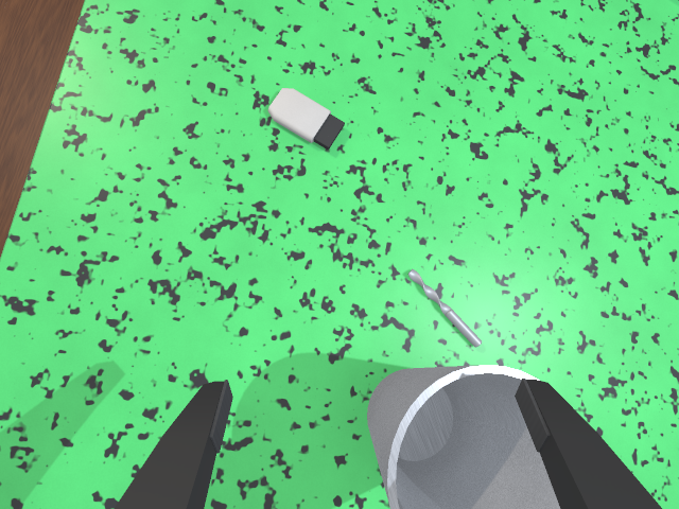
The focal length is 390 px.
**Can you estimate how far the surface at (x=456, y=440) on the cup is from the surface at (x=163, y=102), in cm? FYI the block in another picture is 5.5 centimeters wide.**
26.9 centimeters

